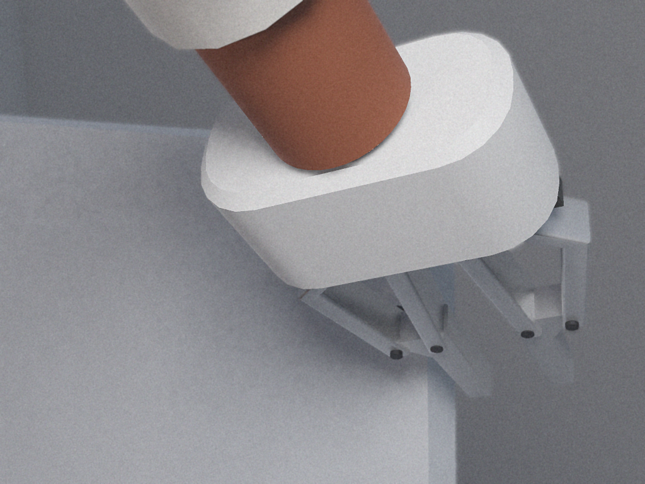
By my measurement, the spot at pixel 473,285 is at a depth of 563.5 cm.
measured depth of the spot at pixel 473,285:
563.5 cm.
